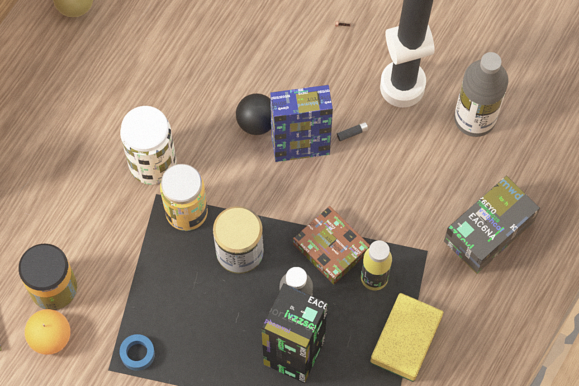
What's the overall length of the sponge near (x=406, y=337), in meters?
0.12 meters
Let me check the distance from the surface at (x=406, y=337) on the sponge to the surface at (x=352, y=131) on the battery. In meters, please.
0.36 meters
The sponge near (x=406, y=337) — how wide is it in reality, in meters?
0.07 meters
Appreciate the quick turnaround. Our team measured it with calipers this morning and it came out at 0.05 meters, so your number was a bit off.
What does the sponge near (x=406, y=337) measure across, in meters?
0.05 meters
